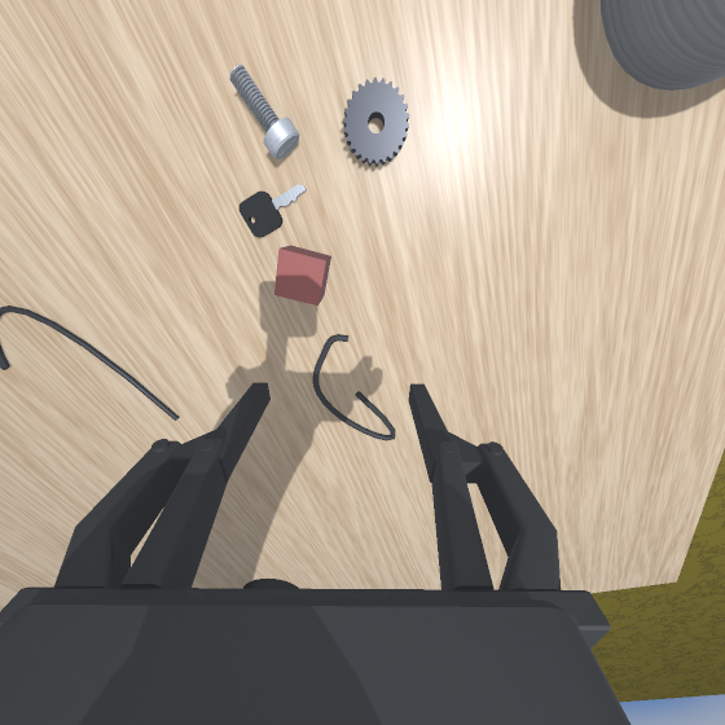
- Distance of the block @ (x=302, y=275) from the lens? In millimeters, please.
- 164 mm
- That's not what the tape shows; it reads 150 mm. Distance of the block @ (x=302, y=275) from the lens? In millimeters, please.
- 150 mm
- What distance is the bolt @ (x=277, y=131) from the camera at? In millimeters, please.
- 128 mm
